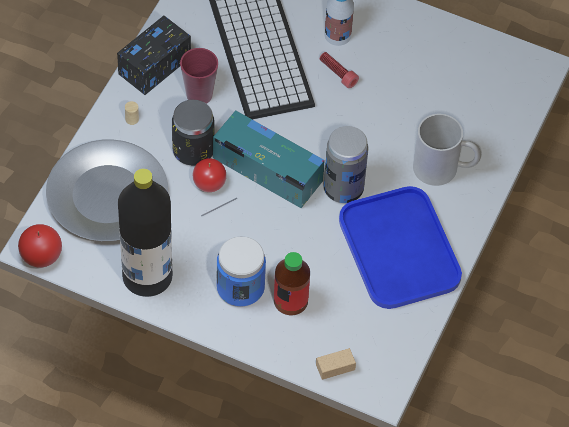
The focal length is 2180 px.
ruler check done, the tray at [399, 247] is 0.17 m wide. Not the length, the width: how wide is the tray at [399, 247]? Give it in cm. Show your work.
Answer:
Actual size: about 17.0 cm (given)
So the width is 17.0 cm.
